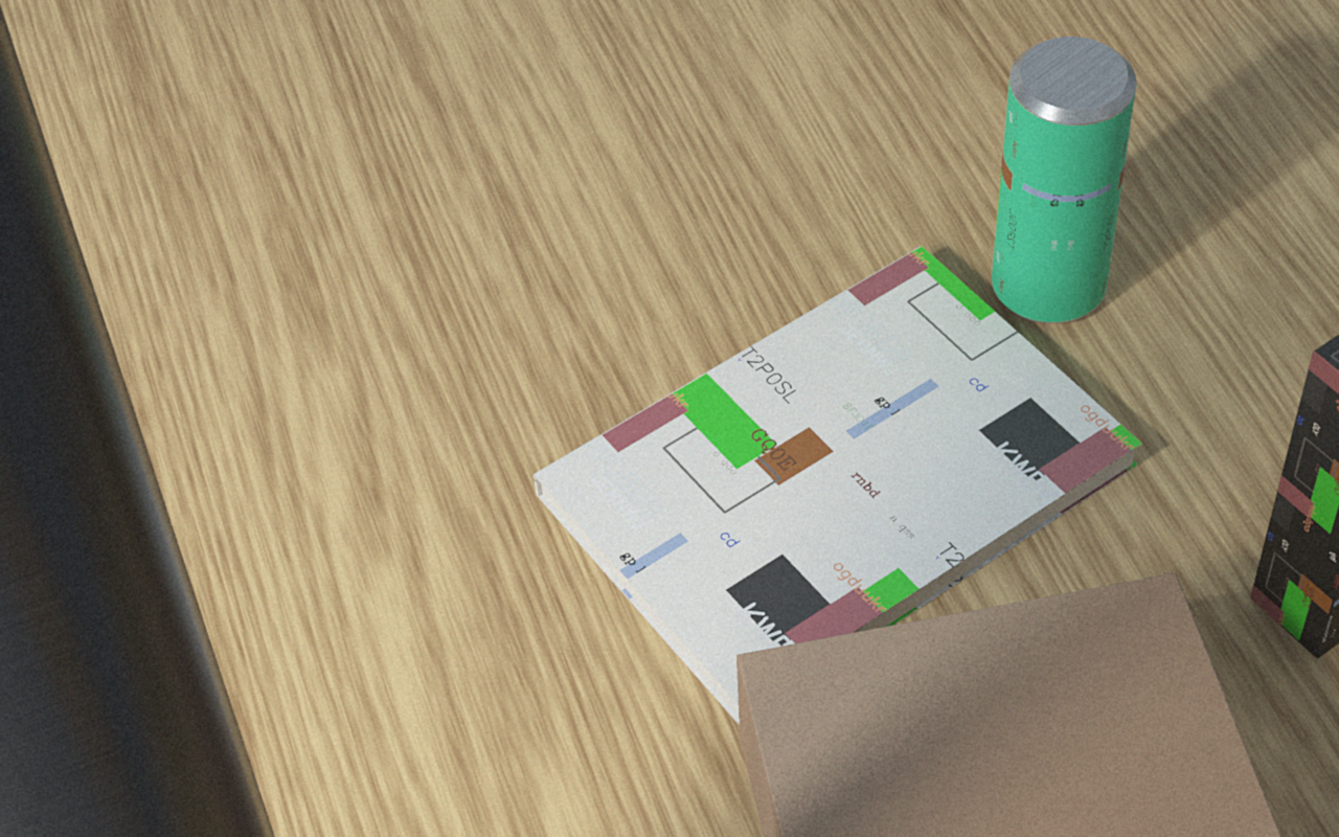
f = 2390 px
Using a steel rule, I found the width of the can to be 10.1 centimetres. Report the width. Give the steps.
True span ~ 10.1 cm (as stated)
So the width is 10.1 cm.
